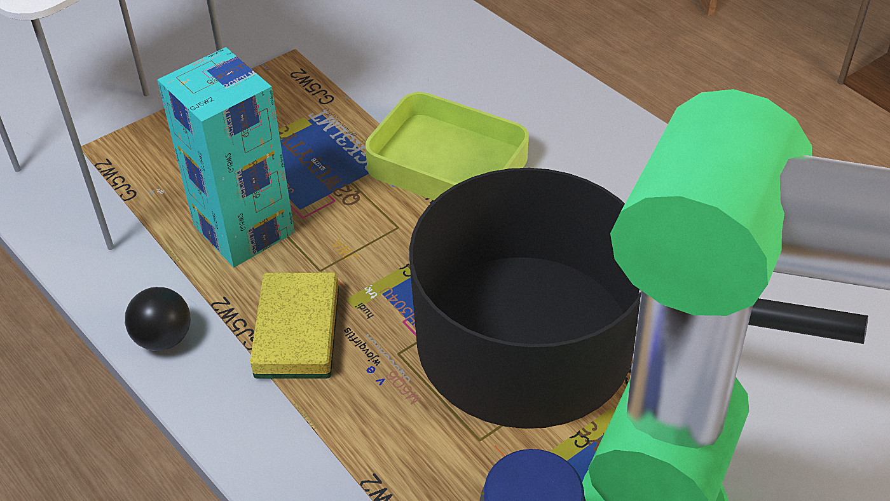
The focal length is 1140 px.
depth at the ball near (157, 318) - 0.983 m
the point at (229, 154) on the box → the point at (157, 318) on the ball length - 0.155 m
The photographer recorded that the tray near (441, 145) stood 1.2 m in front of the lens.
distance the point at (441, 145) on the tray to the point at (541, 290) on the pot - 0.223 m
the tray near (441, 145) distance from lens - 1.2 m
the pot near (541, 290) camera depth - 1.061 m
